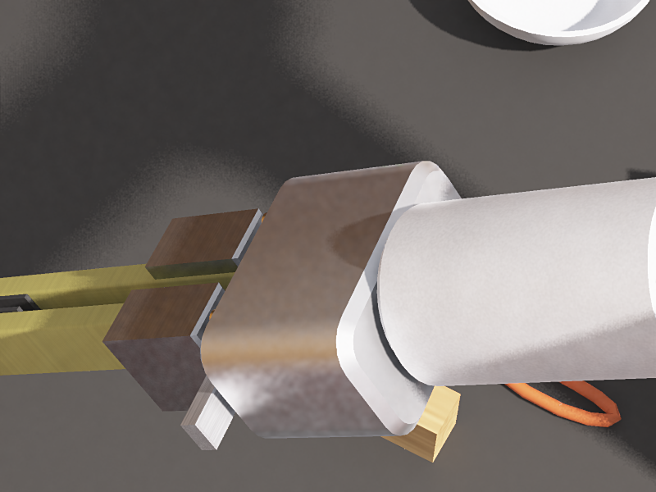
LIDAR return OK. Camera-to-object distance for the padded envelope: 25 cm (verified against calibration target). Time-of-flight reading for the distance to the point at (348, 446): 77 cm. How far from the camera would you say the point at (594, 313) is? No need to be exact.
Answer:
41 cm.
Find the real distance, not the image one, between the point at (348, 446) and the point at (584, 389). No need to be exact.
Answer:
10 cm.
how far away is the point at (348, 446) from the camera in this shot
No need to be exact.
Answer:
77 cm.
